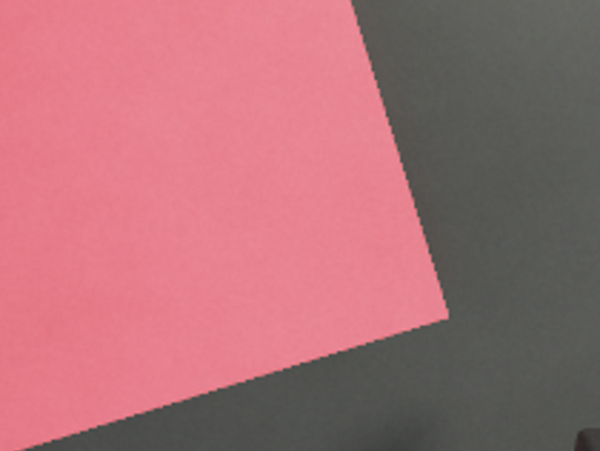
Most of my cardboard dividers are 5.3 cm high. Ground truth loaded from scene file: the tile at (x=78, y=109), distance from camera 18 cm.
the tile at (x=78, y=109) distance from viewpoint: 18 cm
